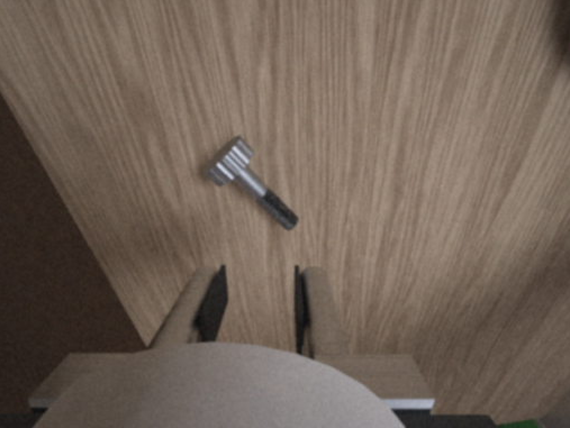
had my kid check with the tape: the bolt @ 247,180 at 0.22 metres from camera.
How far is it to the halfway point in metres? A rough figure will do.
That would be 0.11 metres.

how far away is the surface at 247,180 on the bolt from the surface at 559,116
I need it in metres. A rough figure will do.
It comes to 0.29 metres.

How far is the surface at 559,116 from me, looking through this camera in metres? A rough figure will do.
The camera is 0.25 metres from the surface at 559,116.

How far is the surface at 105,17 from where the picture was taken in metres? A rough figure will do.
That's 0.18 metres.

